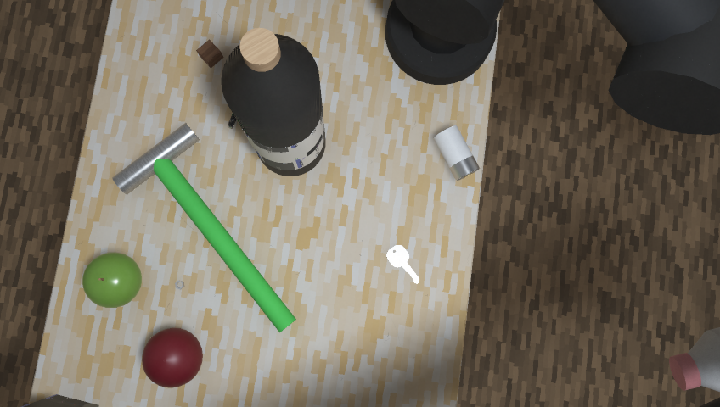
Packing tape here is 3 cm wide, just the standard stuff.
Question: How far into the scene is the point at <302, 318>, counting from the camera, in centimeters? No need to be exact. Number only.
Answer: 77

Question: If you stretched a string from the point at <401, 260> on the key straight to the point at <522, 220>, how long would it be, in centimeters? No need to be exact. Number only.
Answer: 101

